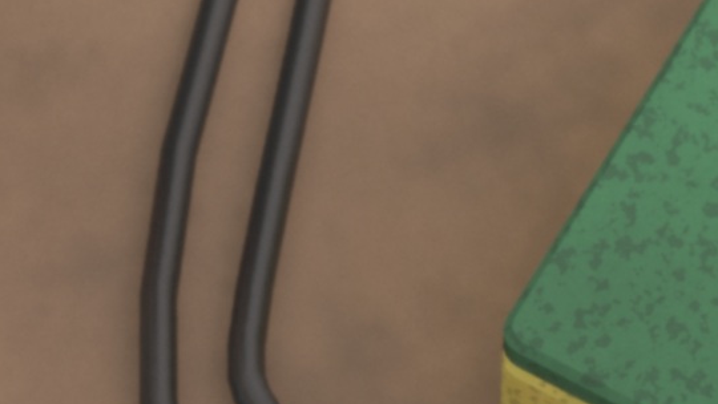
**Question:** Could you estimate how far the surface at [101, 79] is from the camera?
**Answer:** About 38.2 centimeters from the camera.

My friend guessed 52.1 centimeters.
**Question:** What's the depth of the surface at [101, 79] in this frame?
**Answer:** Depth: 38.2 centimeters.

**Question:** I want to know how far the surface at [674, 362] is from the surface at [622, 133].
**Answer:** The distance is about 2.9 centimeters.

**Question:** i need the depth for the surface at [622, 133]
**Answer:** Approximately 34.9 centimeters.

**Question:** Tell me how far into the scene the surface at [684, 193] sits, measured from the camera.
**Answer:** The depth is 34.5 centimeters.

